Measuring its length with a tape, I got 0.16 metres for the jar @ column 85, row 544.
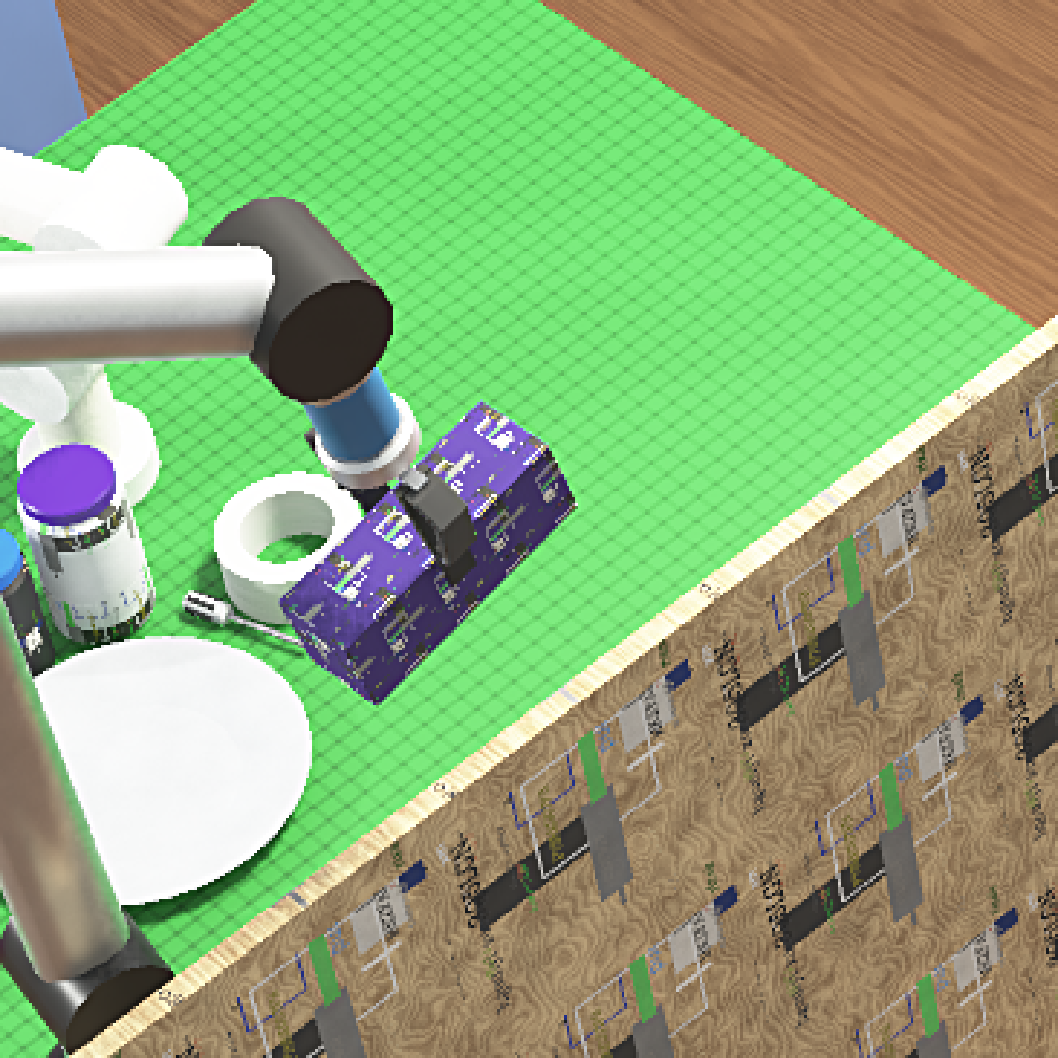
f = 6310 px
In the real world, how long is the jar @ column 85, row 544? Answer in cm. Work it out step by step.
Actual size: about 16.0 cm (from the question)
No estimate is needed, so the answer is 16.0 cm.
